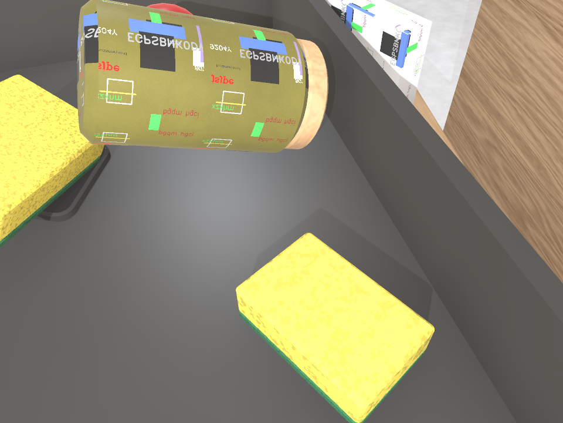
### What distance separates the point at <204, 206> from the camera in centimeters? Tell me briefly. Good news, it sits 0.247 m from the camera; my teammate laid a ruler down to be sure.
The depth of the point at <204, 206> is 24.7 cm.

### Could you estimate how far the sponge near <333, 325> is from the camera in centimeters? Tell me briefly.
The sponge near <333, 325> is at a depth of 17.7 cm.

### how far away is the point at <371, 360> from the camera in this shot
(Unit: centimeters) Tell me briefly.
The depth of the point at <371, 360> is 16.8 cm.

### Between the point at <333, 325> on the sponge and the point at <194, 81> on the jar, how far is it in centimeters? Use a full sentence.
The point at <194, 81> on the jar and the point at <333, 325> on the sponge are 11.7 cm apart.

